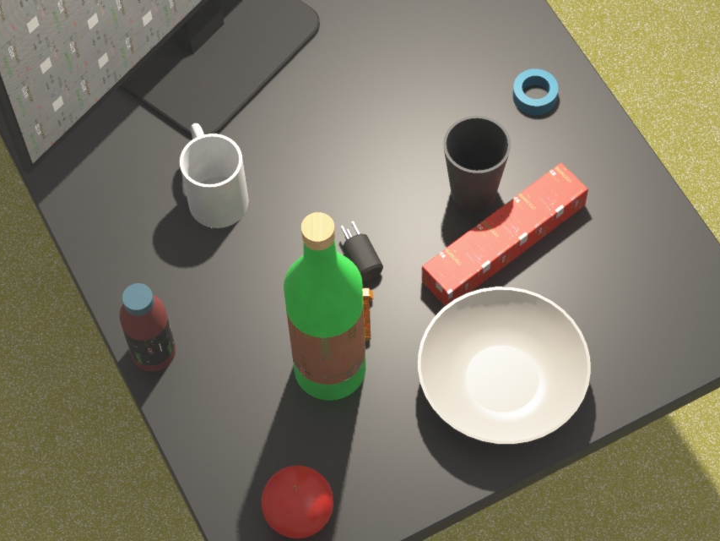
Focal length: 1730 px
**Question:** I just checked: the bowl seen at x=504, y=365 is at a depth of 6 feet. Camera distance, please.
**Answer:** 6 feet

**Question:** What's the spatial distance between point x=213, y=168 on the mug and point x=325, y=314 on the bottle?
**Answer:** 1.1 feet

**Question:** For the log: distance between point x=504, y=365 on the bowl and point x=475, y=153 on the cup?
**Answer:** 0.8 feet

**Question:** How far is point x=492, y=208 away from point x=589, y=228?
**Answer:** 0.4 feet

